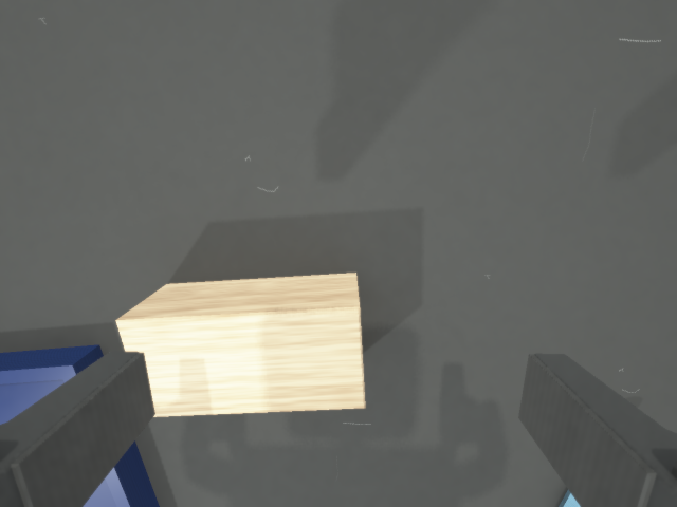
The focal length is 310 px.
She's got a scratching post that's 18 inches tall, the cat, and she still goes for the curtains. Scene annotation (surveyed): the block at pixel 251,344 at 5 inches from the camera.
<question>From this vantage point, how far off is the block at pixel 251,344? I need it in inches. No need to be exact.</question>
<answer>5 inches</answer>
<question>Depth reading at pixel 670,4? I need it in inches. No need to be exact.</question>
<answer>5 inches</answer>
